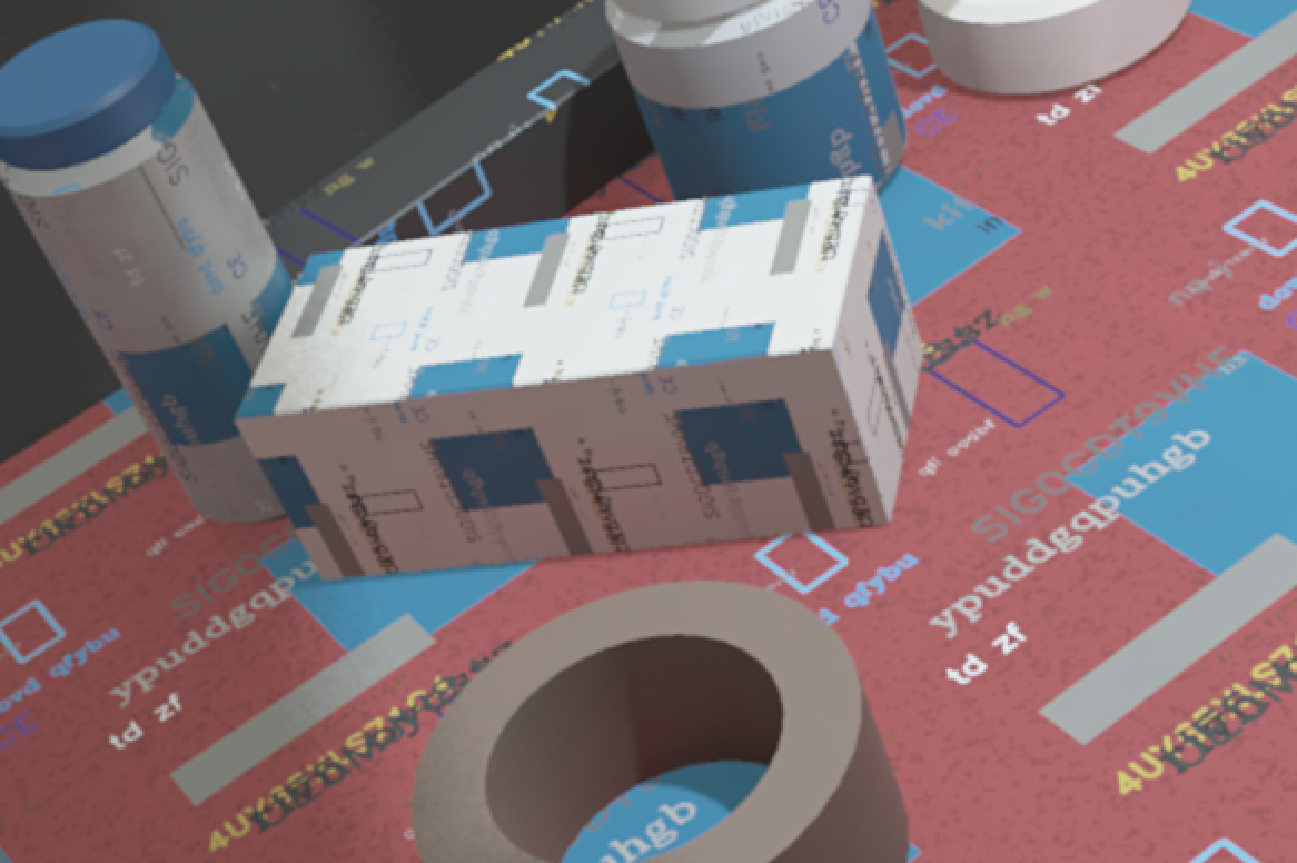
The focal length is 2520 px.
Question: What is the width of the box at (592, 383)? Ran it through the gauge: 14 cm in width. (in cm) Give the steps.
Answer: Real size = 14.0 cm (from the question)
So the width is 14.0 cm.
